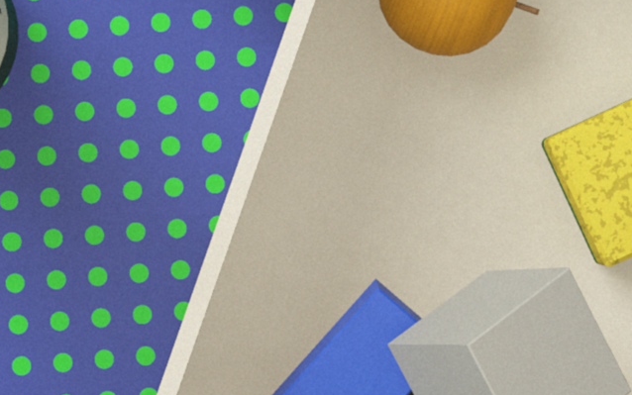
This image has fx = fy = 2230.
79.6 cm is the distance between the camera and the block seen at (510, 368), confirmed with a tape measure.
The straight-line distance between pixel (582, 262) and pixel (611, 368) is 11.1 cm.
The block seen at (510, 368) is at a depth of 79.6 cm.
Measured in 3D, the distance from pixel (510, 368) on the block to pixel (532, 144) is 15.3 cm.
